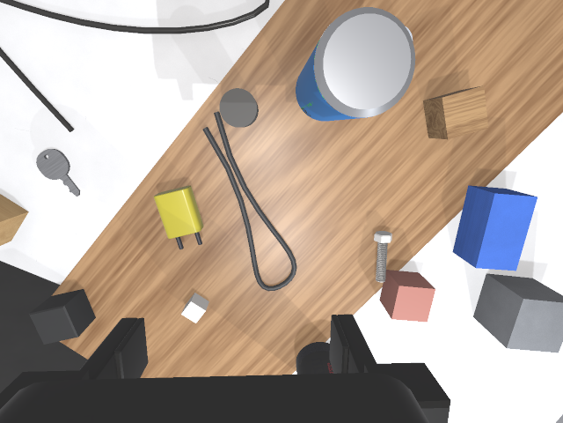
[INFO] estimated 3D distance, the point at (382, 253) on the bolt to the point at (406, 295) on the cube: 4.5cm
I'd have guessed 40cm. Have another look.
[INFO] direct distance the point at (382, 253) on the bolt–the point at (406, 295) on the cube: 4.5cm
